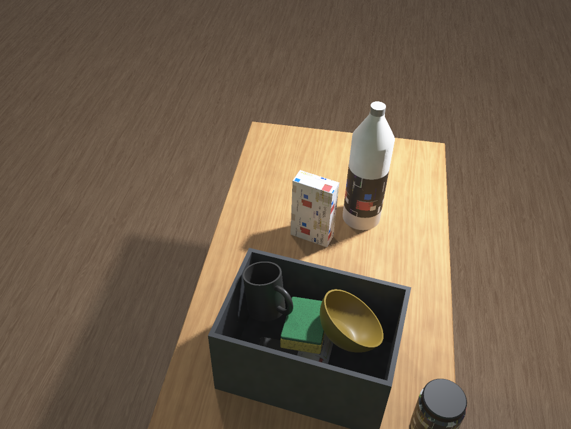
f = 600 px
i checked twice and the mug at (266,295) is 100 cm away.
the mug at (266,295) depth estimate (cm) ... 100
